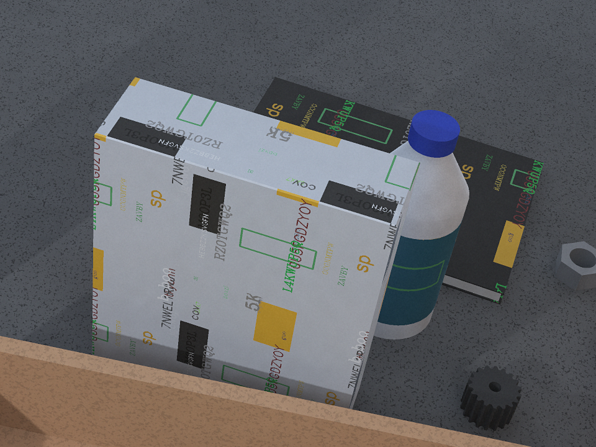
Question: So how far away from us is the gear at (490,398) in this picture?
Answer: 29.5 inches

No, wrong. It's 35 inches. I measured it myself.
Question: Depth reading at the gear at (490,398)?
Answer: 35 inches

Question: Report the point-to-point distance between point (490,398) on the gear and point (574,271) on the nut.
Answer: 7.1 inches

